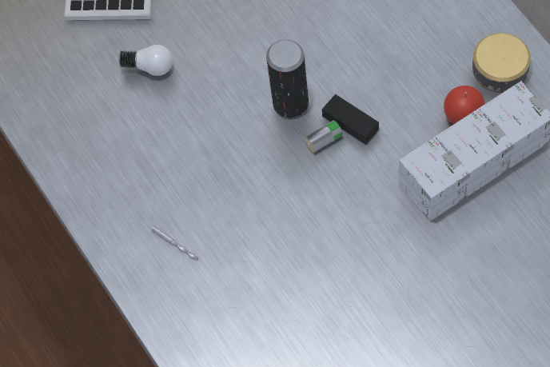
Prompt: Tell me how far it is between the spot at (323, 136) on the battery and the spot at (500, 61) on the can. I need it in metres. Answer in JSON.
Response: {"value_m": 0.29}

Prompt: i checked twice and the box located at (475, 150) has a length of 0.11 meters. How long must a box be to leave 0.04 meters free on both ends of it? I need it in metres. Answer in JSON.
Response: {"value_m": 0.19}

